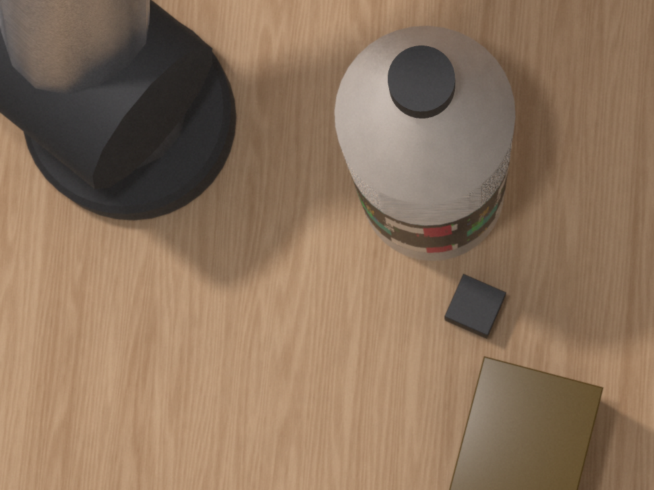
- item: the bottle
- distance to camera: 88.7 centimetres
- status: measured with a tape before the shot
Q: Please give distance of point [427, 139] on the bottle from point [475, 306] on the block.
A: 26.9 centimetres
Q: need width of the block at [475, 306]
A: 3 centimetres
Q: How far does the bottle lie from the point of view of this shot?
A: It's 88.7 centimetres.
